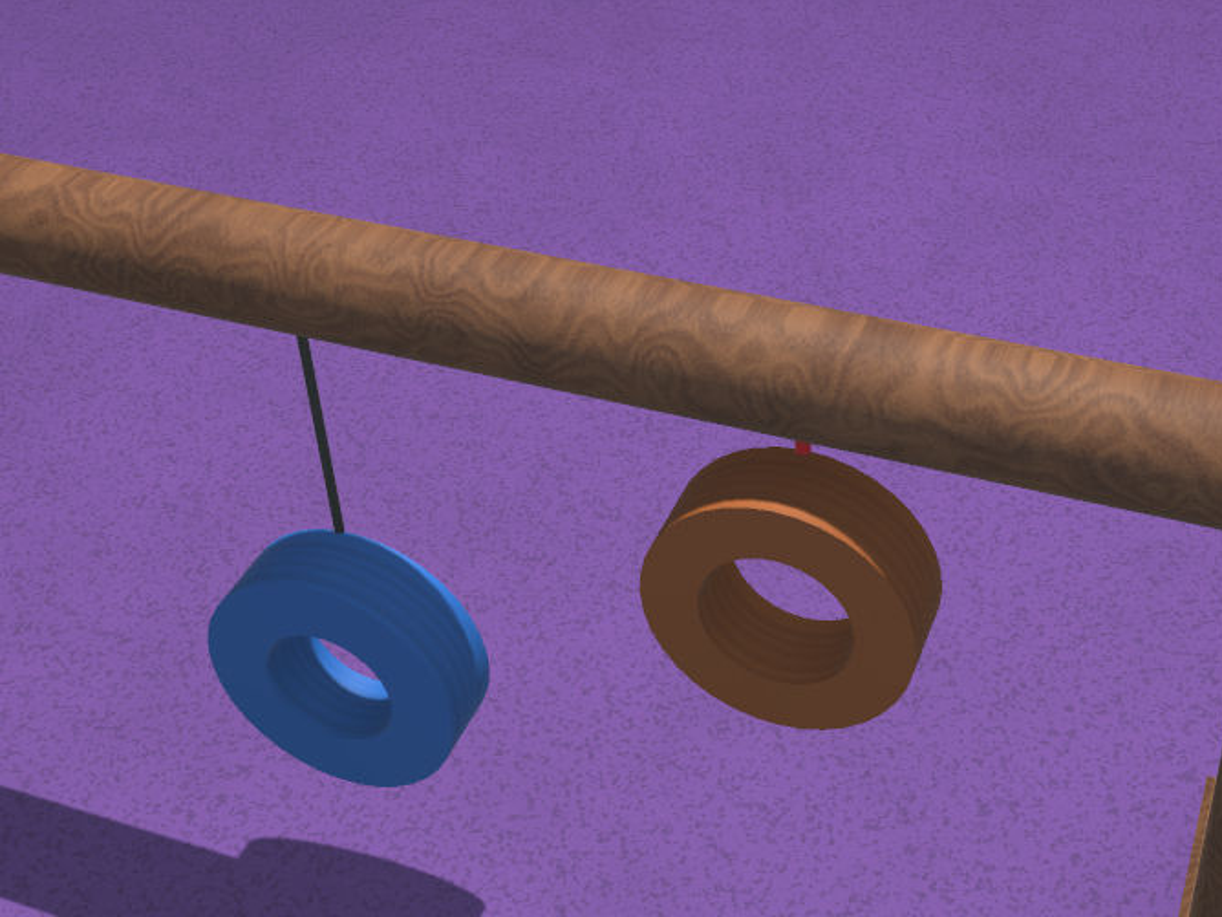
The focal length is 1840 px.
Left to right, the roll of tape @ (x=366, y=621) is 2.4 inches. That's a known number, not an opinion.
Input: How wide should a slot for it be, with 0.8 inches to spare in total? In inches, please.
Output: 3.2 inches
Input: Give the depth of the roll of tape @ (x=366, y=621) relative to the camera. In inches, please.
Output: 16 inches
